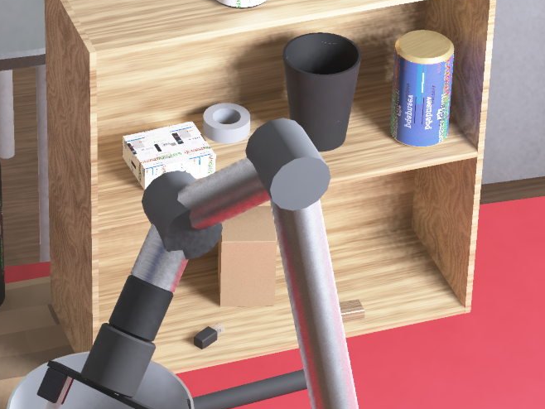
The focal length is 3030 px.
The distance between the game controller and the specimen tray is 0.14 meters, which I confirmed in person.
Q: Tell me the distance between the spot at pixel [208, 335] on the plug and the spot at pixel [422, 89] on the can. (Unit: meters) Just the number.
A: 0.38
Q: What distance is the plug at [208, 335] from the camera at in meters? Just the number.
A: 3.49
